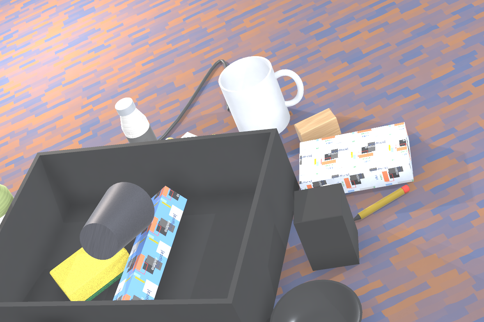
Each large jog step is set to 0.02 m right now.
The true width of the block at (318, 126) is 0.04 m.
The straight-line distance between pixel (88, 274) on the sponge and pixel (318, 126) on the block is 0.41 m.
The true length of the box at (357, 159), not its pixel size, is 0.16 m.
